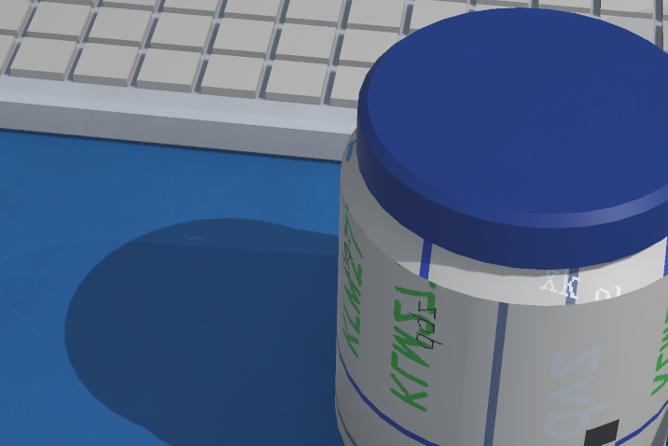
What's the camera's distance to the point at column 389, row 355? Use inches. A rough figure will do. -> About 15 inches.
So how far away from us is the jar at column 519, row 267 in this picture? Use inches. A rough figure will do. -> About 14 inches.
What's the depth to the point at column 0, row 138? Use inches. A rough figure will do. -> About 21 inches.
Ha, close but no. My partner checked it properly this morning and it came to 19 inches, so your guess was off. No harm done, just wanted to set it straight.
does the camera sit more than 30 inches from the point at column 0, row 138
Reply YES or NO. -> NO.
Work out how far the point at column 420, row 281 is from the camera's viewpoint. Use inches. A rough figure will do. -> About 13 inches.
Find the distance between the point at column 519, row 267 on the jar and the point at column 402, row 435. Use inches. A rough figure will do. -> About 2 inches.
